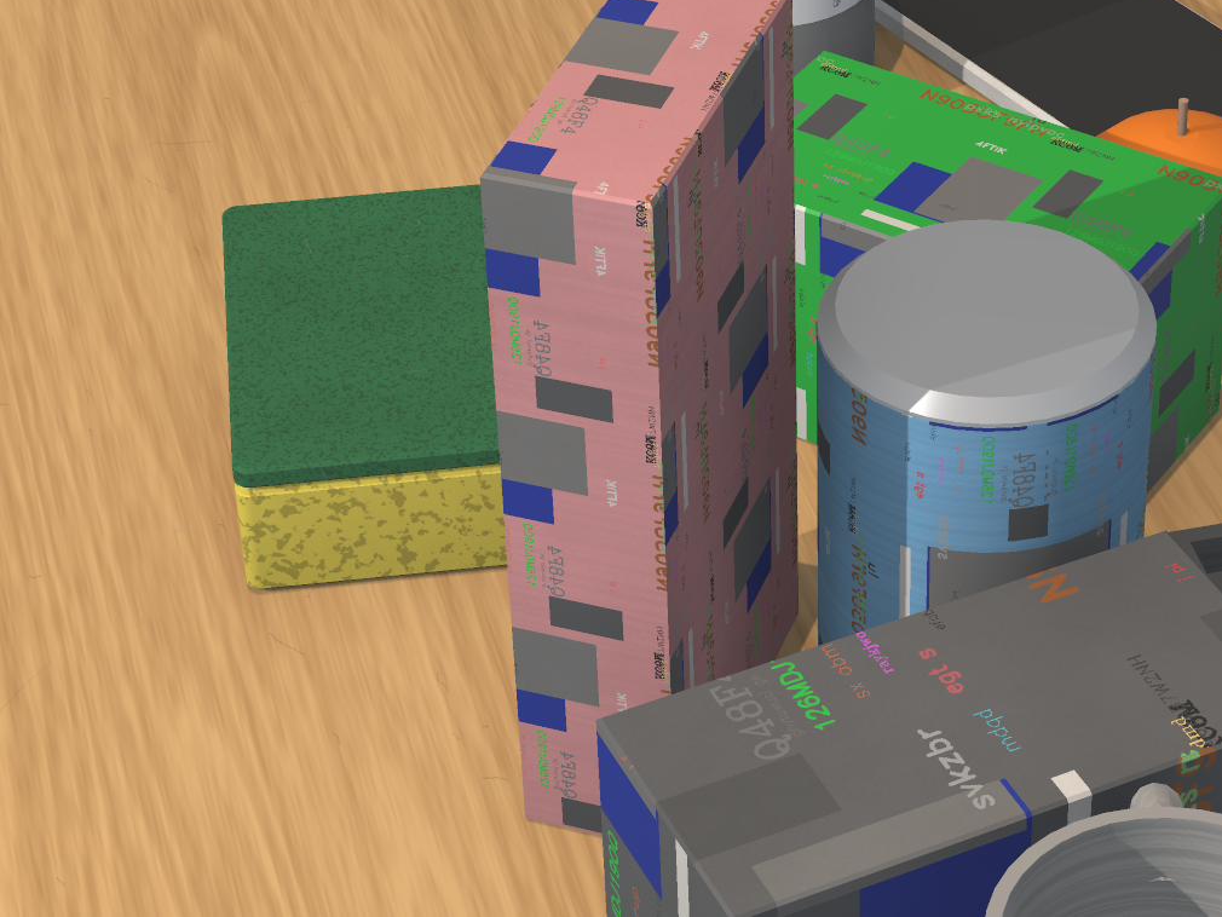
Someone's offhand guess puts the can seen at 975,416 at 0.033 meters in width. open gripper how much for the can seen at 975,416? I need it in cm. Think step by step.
Depth: about 81.1 cm
Endpoints: (817, 433), (1150, 433)
Span in pixels = 1150 - 817 = 333 px
Focal length: about 3710 px
Actual span = depth * span in pixels / focal length = 81.1 * 333 / 3710 = 7.3 cm
